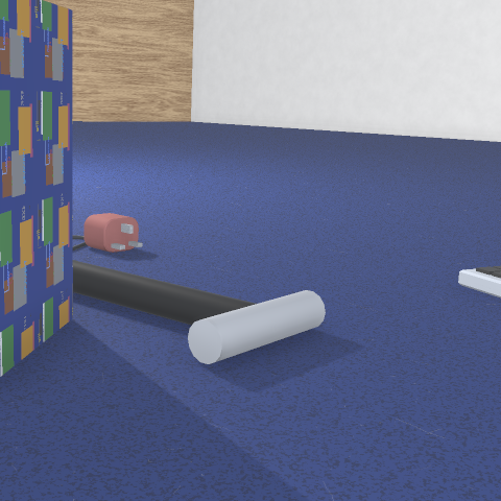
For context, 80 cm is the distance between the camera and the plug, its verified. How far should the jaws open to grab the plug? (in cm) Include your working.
Depth ~ 80.0 cm, as given
Edge pixels: (112, 214), (112, 252)
Apparent size = 252 - 214 = 38 px
Focal length ~ 800 px
Physical size = depth * apparent size / focal length = 80.0 * 38 / 800 = 3.8 cm
